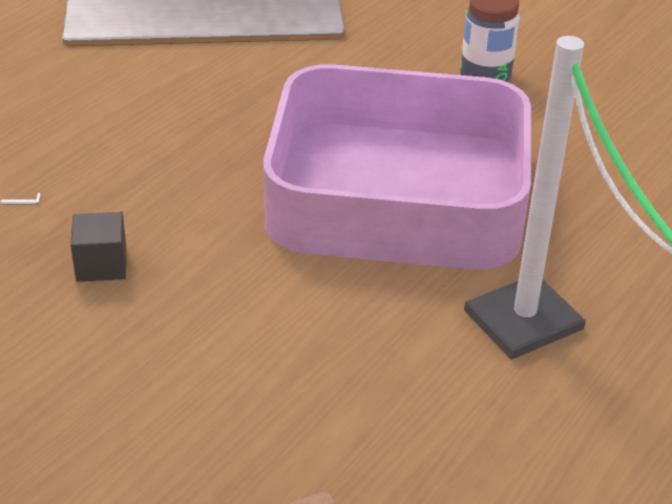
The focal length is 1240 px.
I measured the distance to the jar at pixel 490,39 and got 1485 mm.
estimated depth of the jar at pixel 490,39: 1485 mm
